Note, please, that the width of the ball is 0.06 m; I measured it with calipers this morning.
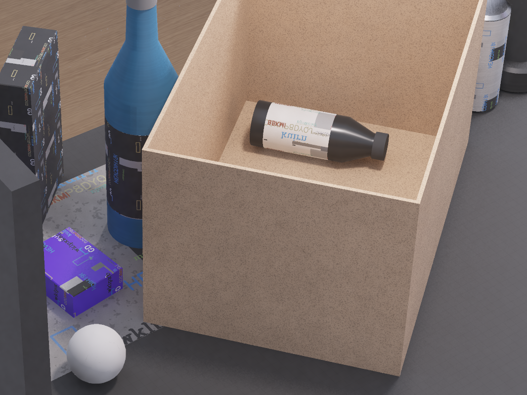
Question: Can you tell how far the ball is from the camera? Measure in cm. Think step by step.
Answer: True span ~ 6.0 cm (from the question)
Edge pixels: (66, 353), (125, 353)
Span in the image = 125 - 66 = 59 px
Focal length ~ 1870 px
Depth = focal length * true span / span in the image = 1870 * 6.0 / 59 = 190.2 cm
